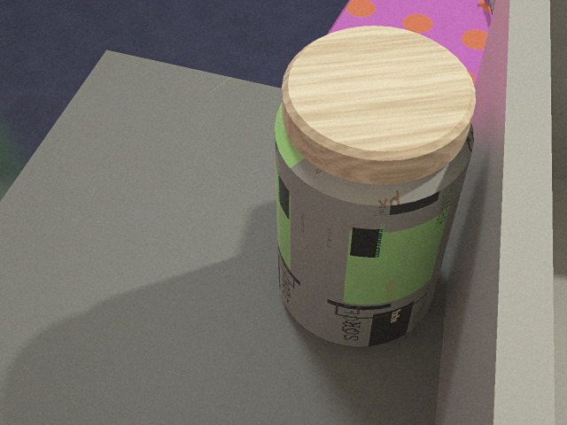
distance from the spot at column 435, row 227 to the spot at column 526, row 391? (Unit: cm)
9 cm
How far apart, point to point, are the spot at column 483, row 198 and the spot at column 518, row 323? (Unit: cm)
7.5 cm
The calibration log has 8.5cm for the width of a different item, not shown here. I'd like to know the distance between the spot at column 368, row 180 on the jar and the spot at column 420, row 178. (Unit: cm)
1.8 cm
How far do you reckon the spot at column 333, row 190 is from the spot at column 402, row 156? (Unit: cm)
2.6 cm
